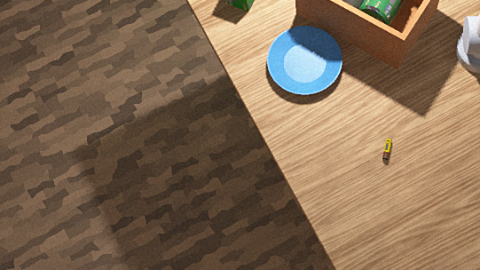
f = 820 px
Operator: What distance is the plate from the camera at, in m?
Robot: 2.04 meters
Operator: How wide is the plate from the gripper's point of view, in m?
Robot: 0.18 meters
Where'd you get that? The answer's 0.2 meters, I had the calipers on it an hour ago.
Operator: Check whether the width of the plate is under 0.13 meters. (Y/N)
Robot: N
